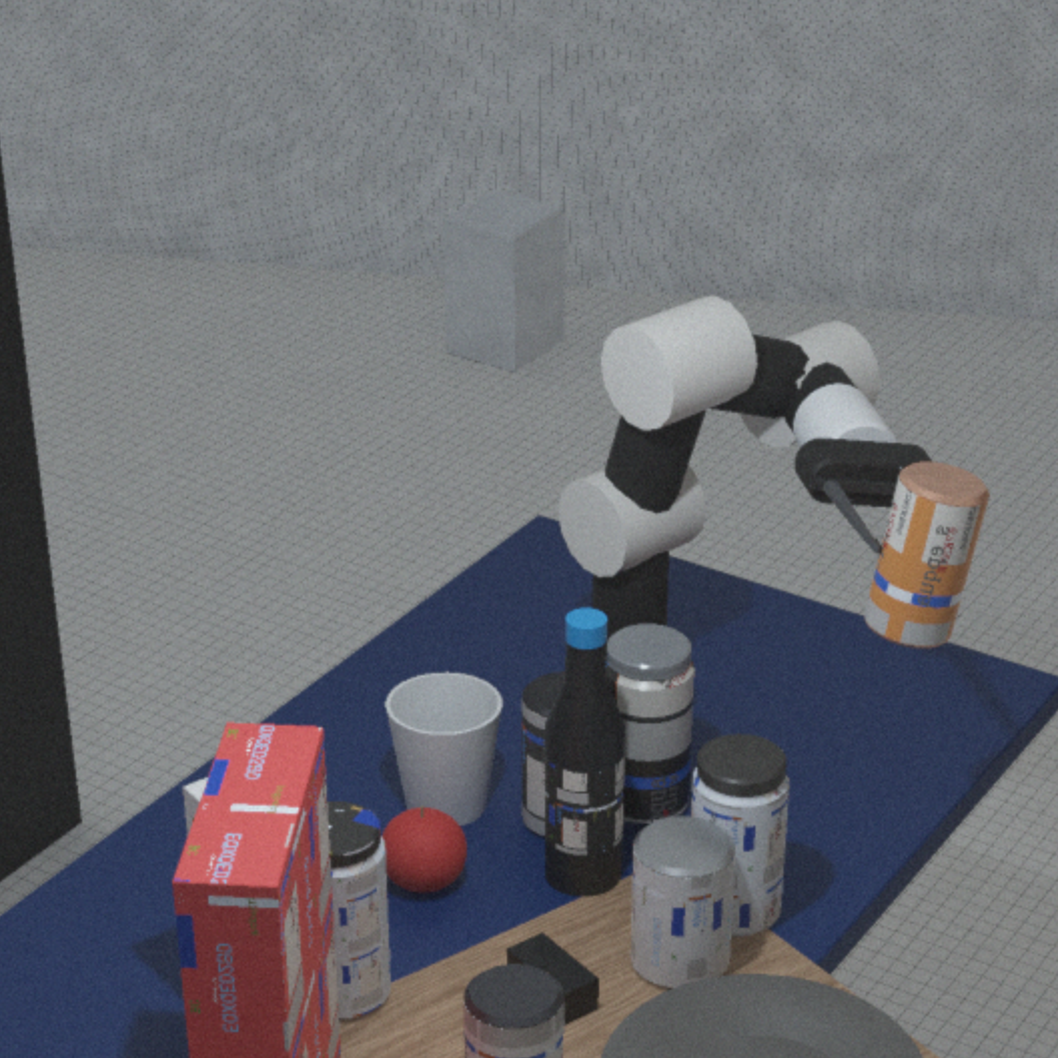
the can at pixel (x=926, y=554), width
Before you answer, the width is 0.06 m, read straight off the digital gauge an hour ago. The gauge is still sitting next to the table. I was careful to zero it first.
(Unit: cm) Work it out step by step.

Physical size ≈ 6.0 cm (from the question)
No estimate is needed, so the answer is 6.0 cm.
